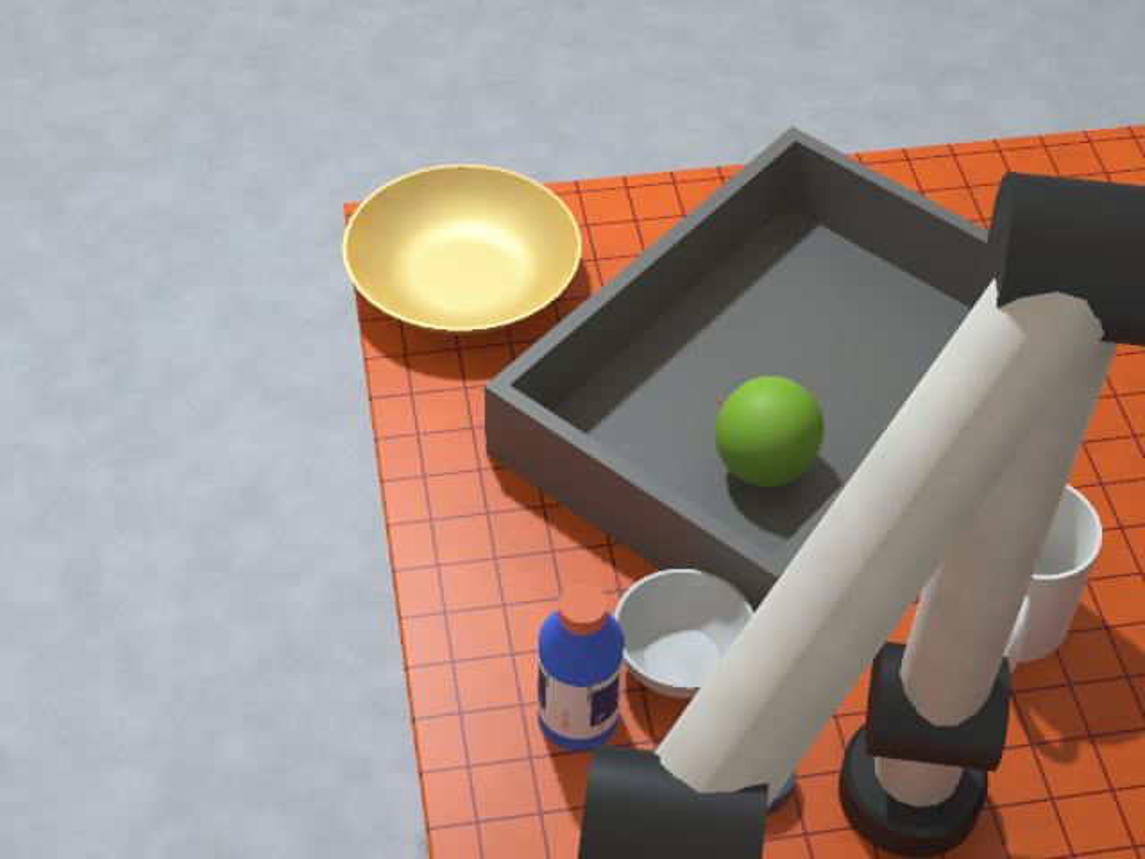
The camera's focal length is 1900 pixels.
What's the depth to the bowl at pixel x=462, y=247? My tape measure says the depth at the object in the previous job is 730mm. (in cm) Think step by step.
Physical size: about 18.8 cm
Endpoints: (344, 249), (580, 249)
Size in the image = 580 - 344 = 236 px
Depth = focal length * physical size / size in the image = 1900 * 18.8 / 236 = 151.4 cm
